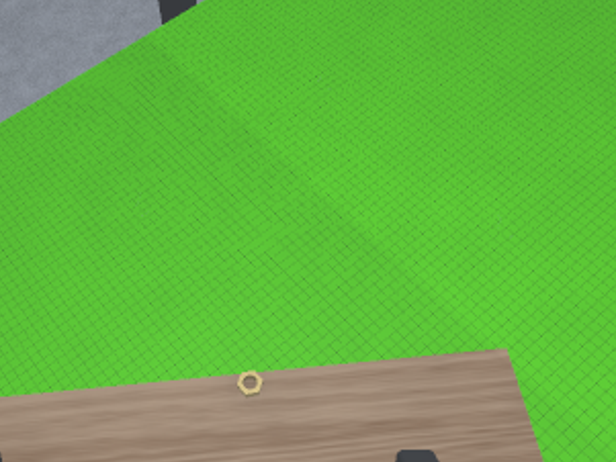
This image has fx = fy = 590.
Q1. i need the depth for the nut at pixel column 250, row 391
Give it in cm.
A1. about 48.5 centimeters

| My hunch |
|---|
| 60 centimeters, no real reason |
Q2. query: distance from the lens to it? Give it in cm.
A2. about 48.5 centimeters

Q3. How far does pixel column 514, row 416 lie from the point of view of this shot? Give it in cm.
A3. about 50.6 centimeters

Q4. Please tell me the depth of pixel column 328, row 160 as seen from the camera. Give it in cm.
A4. about 63.2 centimeters

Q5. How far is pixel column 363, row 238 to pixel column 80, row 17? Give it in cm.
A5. about 174.7 centimeters

